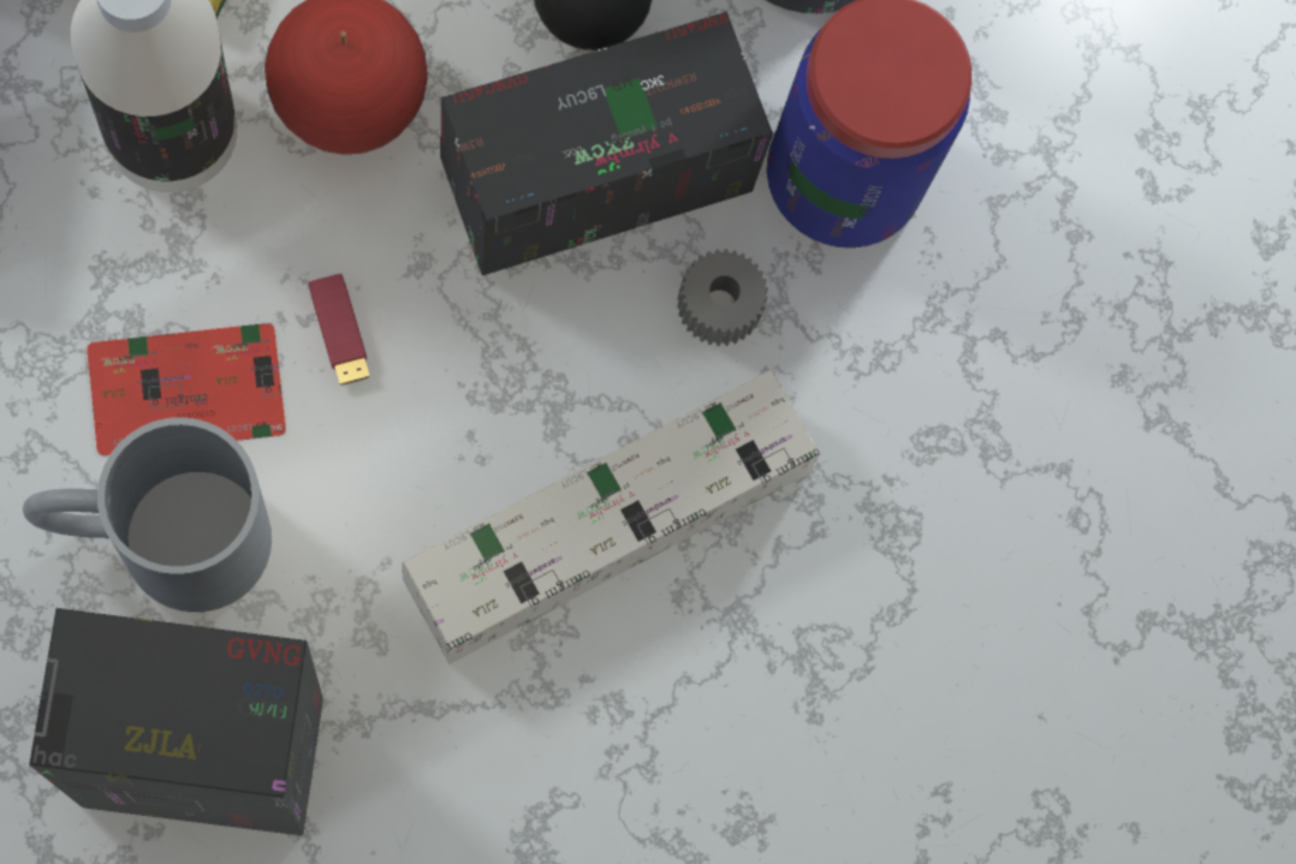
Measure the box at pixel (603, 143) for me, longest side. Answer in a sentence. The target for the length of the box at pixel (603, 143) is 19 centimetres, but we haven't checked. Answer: The overall length of the box at pixel (603, 143) works out to 14.3 centimetres.
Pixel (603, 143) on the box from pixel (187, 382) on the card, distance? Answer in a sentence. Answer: The straight-line distance between pixel (603, 143) on the box and pixel (187, 382) on the card is 22.1 centimetres.
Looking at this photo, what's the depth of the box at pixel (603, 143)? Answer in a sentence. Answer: Along the camera's viewing axis, the box at pixel (603, 143) is 112.4 centimetres out.
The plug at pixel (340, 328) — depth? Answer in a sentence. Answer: The camera sees the plug at pixel (340, 328) at a depth of 116.7 centimetres.
